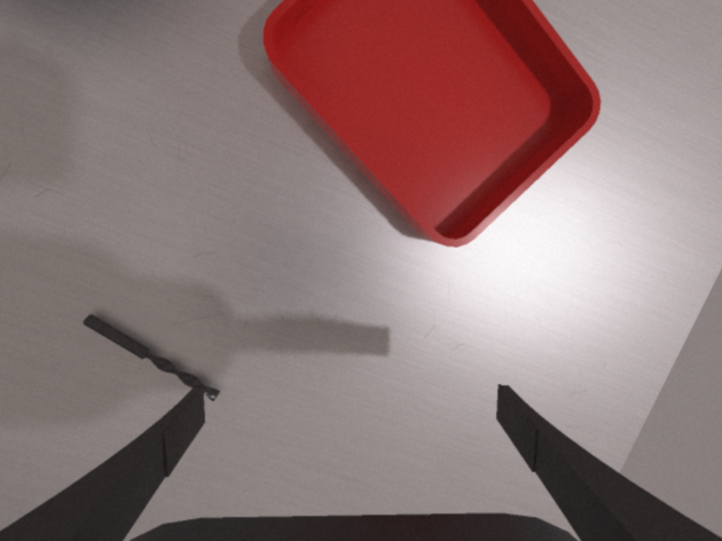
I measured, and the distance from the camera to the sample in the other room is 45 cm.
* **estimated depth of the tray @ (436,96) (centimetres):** 16.7
